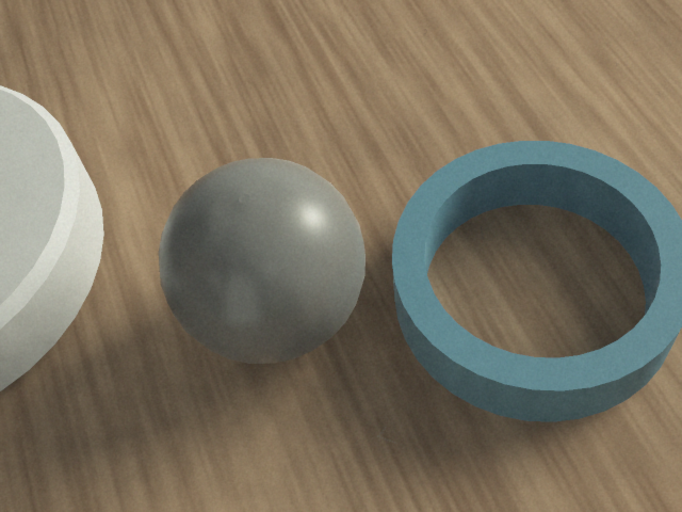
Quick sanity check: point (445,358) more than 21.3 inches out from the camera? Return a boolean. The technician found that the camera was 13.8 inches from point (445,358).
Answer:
False
